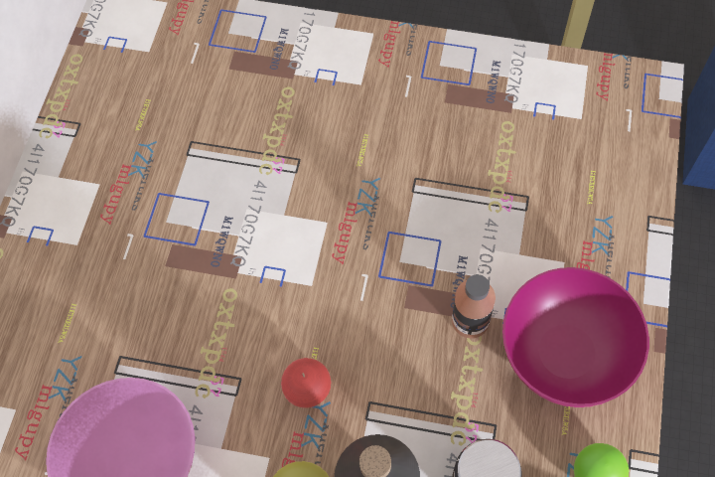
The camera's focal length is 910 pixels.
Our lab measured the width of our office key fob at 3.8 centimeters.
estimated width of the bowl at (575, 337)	18.5 centimeters
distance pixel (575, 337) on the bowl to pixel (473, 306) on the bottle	17.4 centimeters
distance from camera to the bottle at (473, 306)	115 centimeters
